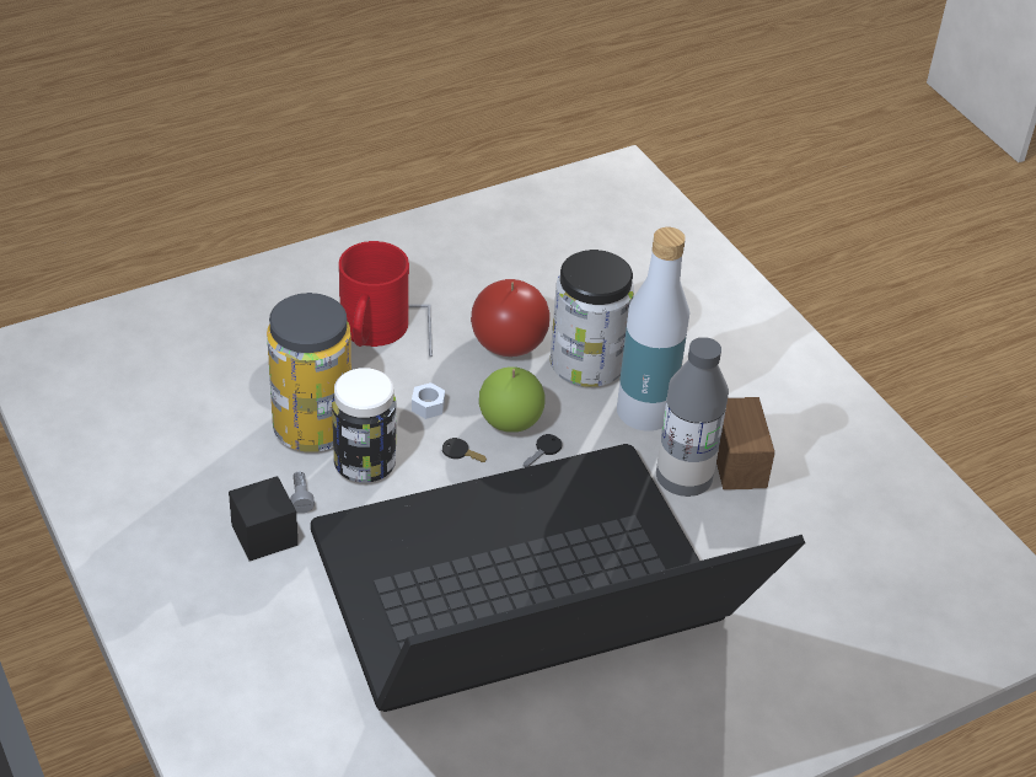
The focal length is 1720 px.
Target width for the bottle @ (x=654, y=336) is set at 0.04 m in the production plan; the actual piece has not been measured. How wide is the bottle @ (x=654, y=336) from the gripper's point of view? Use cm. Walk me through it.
Distance from the camera ≈ 168.4 cm
Edges: (626, 324), (686, 332)
Span in pixels = √((686 - 626)² + (332 - 324)²) = 61 px
Physical span = distance from the camera × span in pixels / focal length = 168.4 × 61 / 1720 = 6.0 cm
